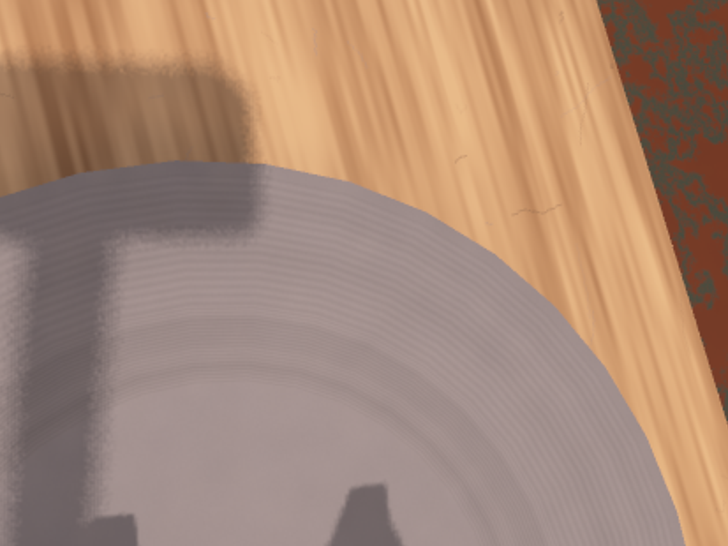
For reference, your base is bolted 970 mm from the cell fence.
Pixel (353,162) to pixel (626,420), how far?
I get 103 mm.
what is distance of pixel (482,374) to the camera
It's about 186 mm away.
